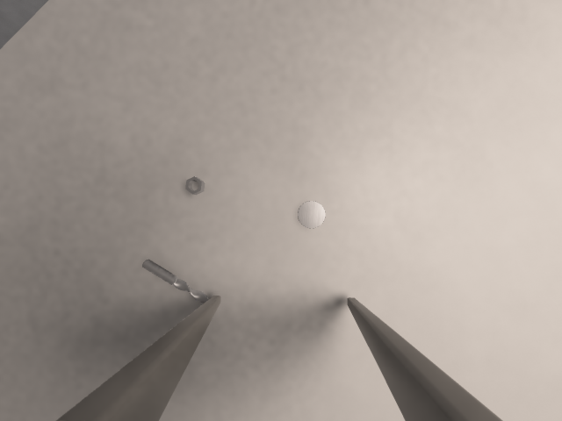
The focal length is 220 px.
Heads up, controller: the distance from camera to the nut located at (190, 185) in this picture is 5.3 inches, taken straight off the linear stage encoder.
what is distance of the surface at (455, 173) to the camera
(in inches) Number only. 5.1
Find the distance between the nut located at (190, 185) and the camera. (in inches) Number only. 5.3
